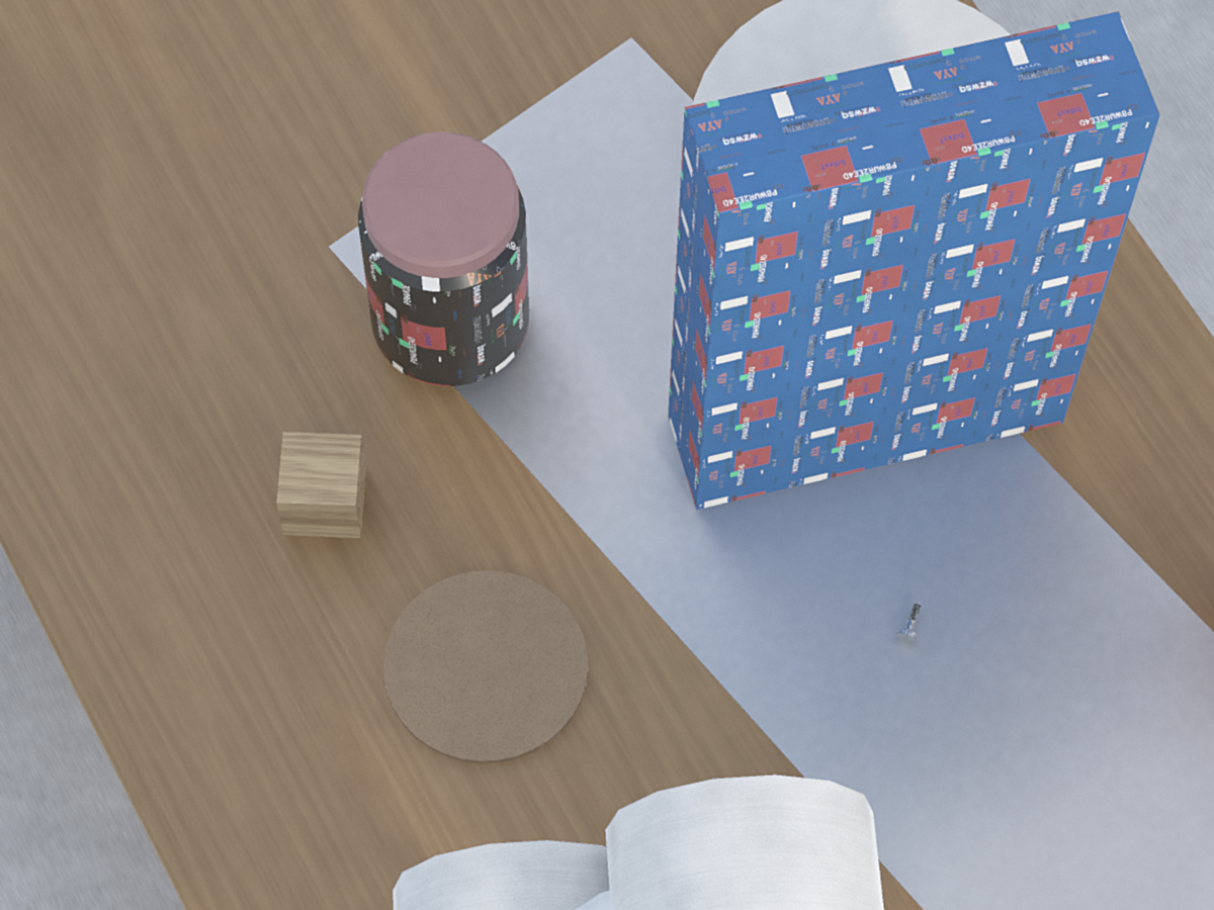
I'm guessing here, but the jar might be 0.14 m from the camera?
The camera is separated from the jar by 1.46 m.
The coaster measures 0.1 m across.
